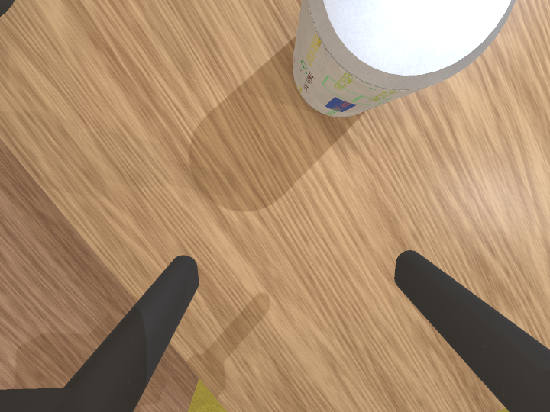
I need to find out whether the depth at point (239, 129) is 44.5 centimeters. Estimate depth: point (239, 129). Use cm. about 20.4 centimetres
